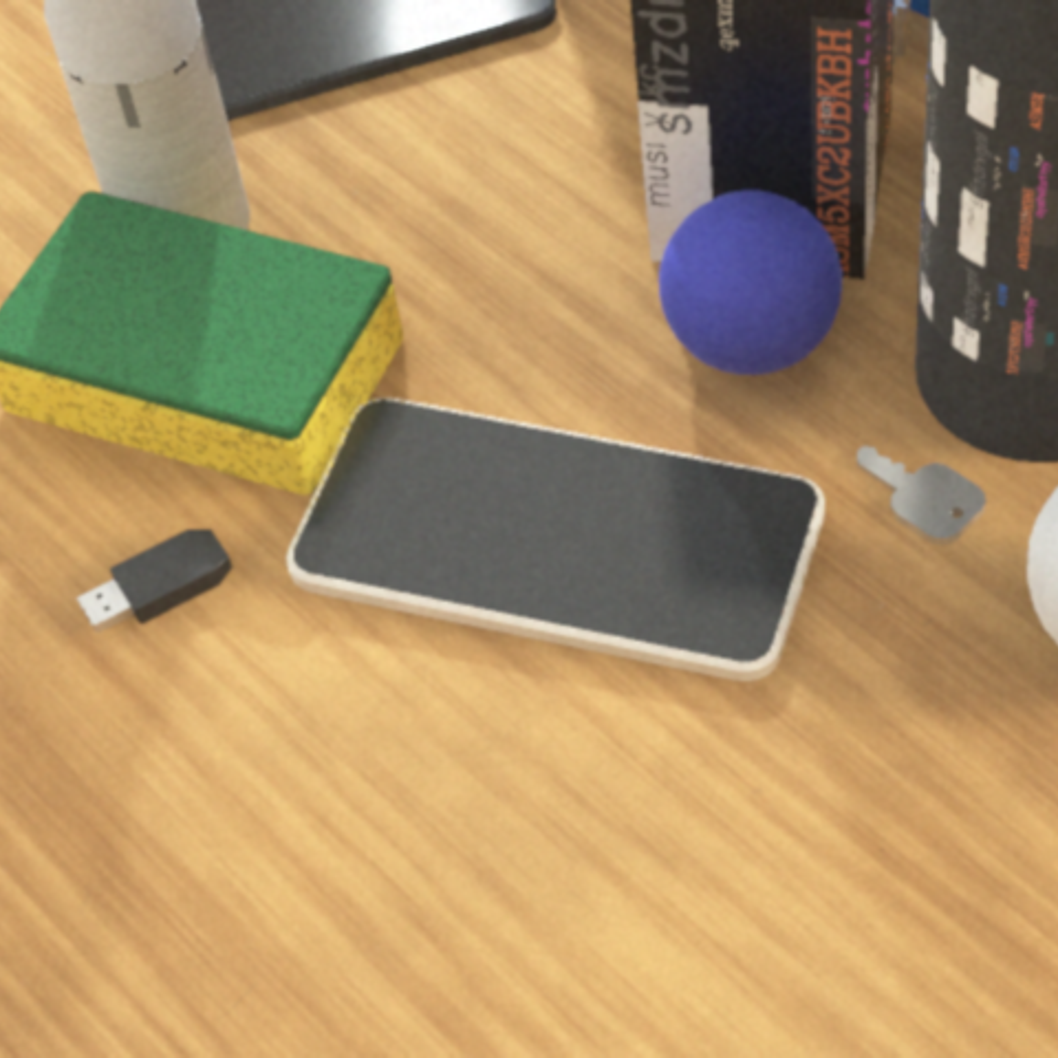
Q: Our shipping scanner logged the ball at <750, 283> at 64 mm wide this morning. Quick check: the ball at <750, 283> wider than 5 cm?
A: Yes
